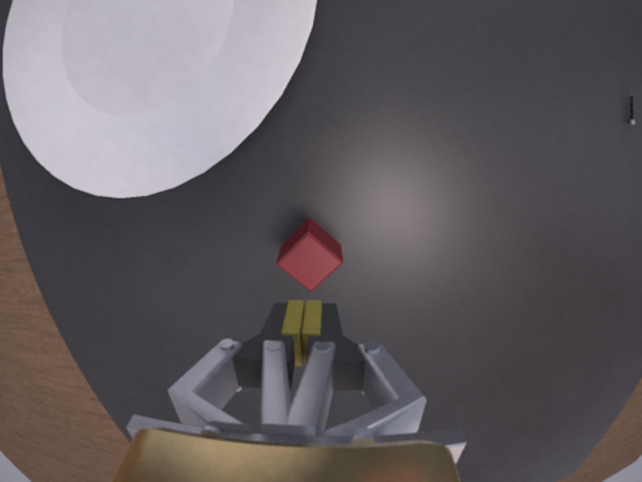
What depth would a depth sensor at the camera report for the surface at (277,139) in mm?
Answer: 185 millimeters
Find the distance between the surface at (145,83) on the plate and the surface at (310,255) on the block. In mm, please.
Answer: 146 millimeters
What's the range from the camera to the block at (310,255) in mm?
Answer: 184 millimeters
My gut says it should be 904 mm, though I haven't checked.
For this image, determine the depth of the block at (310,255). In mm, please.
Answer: 184 millimeters
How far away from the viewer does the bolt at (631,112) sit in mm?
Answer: 164 millimeters
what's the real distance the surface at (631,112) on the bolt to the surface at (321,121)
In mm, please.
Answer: 251 millimeters
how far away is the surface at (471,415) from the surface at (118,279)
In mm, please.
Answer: 358 millimeters
